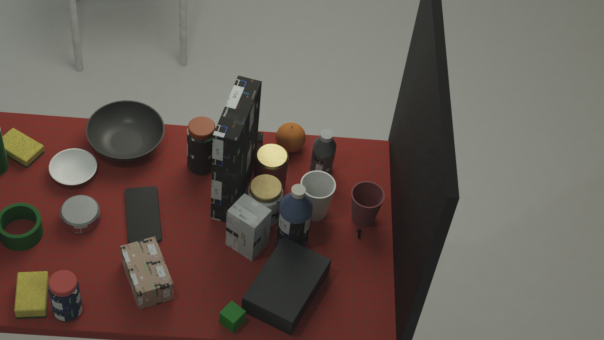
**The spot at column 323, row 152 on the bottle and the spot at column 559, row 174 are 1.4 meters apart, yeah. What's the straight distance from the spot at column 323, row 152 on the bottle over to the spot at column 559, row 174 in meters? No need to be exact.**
1.4 meters

